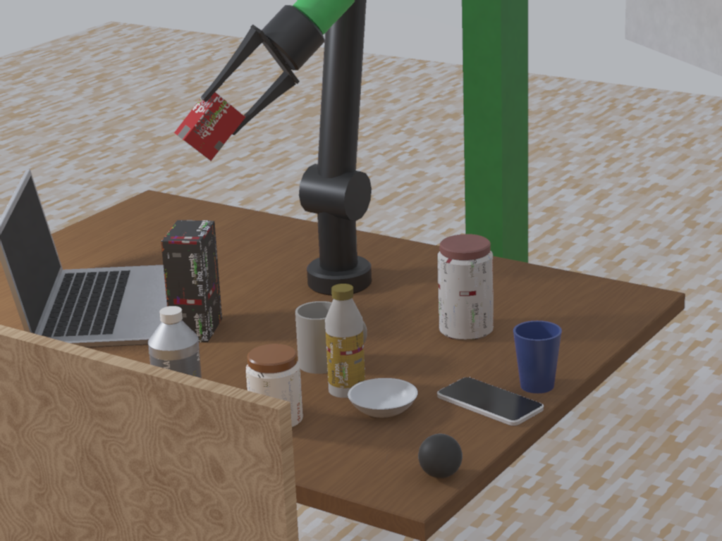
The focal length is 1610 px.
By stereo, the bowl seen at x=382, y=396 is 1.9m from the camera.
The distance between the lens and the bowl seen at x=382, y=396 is 1.9m.
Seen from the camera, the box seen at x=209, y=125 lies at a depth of 1.9m.
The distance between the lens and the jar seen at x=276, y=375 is 1.8m.
